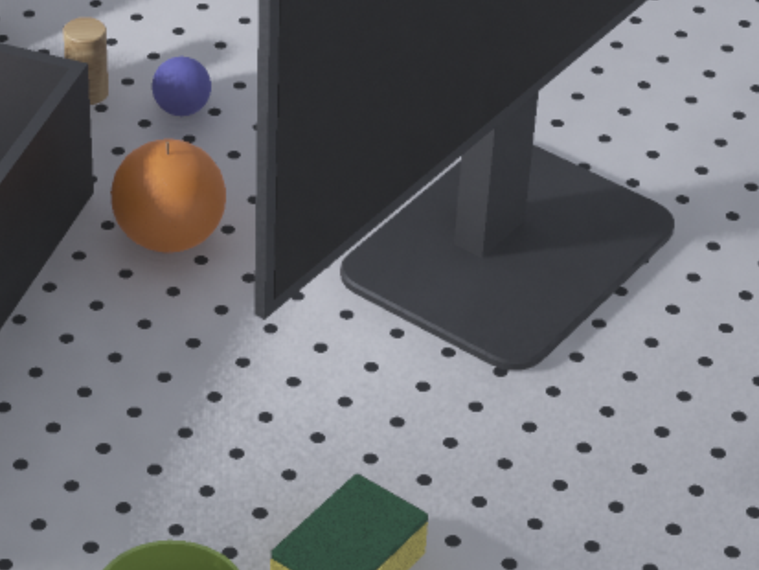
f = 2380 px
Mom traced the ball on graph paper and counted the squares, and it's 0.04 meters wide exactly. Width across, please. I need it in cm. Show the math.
True span = 4.0 cm, as given
So the width is 4.0 cm.
